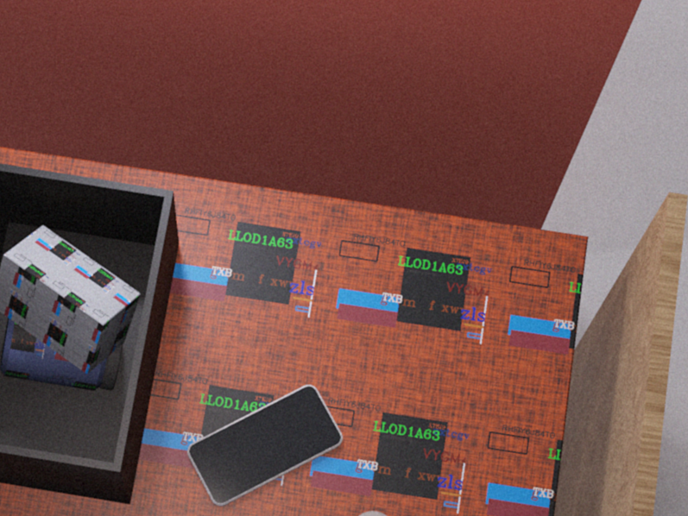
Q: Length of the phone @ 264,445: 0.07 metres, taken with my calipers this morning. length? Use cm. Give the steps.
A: True size = 7.0 cm (given)
Answer: 7.0 cm
